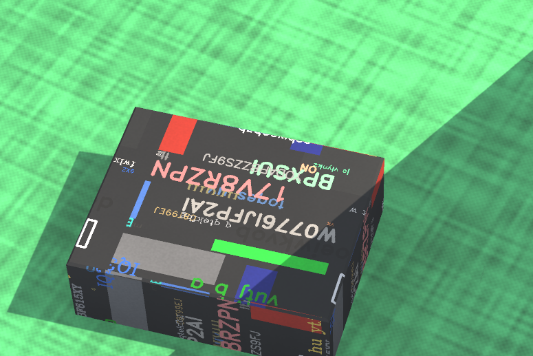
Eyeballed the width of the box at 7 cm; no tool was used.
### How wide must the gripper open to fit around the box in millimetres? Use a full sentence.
The width of the box is 87 millimetres.

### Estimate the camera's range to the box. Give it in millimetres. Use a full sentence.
Seen from the camera, the box lies at a depth of 623 millimetres.

